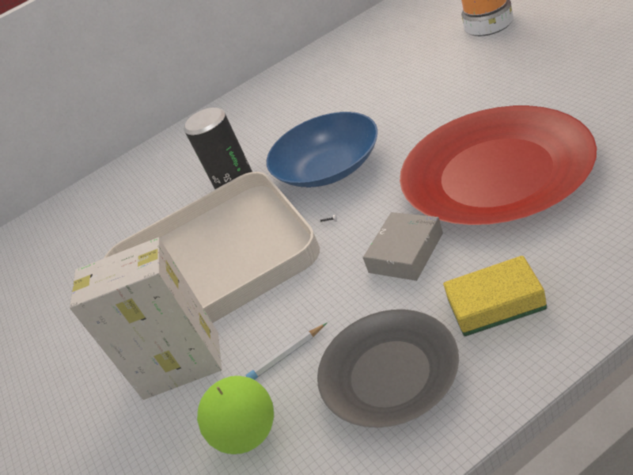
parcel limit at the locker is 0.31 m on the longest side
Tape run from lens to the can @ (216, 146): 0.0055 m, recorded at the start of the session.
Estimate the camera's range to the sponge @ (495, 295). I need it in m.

0.708 m.

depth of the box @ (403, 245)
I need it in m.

0.812 m.

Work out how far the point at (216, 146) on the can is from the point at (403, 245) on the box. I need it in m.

0.349 m.

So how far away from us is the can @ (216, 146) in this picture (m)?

I think there's been a mix-up: it looks like 1.009 m, not 0.0055 m.

